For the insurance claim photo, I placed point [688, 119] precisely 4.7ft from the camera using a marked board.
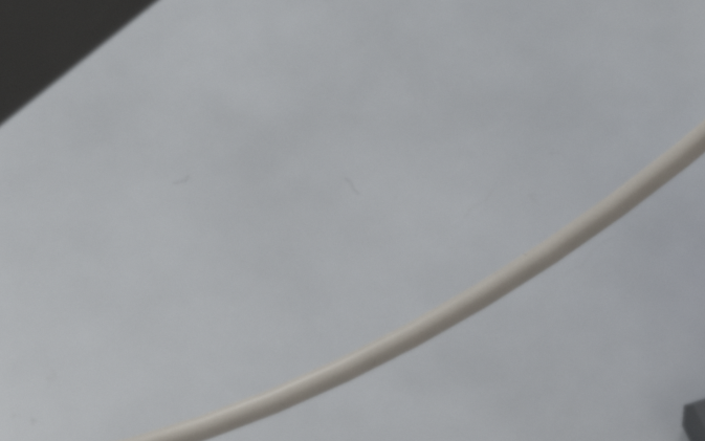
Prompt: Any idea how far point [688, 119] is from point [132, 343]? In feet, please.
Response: 0.6ft

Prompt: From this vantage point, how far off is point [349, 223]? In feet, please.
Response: 4.6ft

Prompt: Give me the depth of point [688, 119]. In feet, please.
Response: 4.7ft

